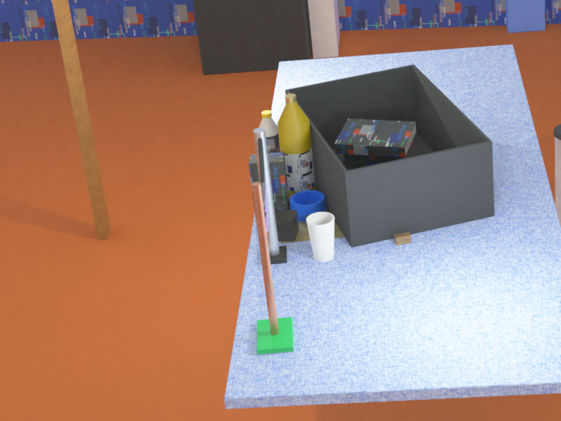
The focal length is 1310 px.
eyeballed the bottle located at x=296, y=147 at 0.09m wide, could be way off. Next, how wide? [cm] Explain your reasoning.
Depth ≈ 361.4 cm
Edge pixels: (280, 147), (311, 143)
Size in pixels = sqrt((311 - 280)^2 + (147 - 143)^2) = 31 px
True size = depth * size in pixels / focal length = 361.4 * 31 / 1310 = 8.6 cm
